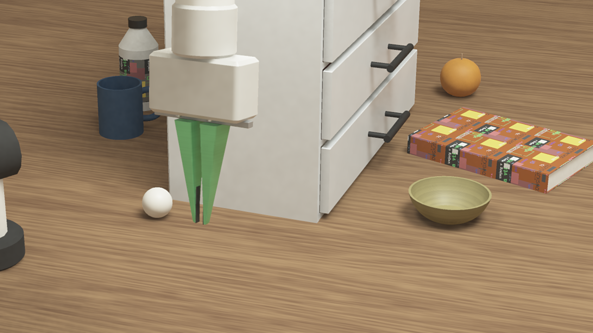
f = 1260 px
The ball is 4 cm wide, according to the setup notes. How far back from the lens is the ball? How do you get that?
Real span ≈ 4.0 cm (from the question)
Edge pixels: (142, 202), (172, 202)
Span in the image = 172 - 142 = 30 px
Depth = focal length × real span / span in the image = 1260 × 4.0 / 30 = 168.0 cm
